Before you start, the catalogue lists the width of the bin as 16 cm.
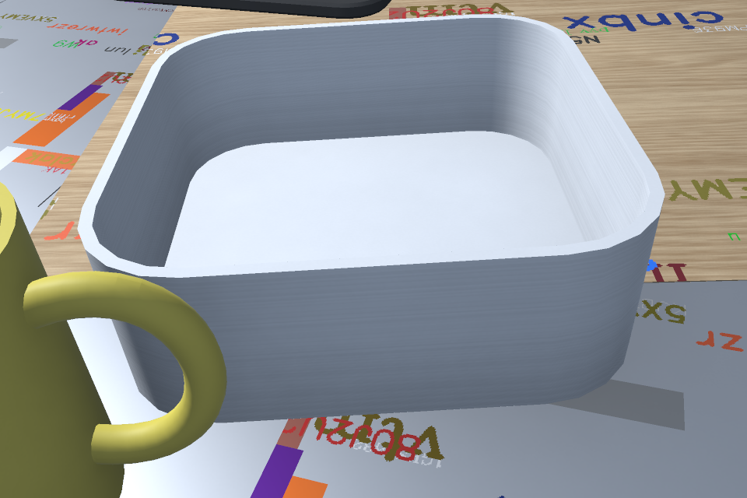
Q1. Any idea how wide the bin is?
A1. According to the information above, 16 cm.

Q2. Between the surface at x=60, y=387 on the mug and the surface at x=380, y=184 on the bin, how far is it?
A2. I get 17.2 cm.

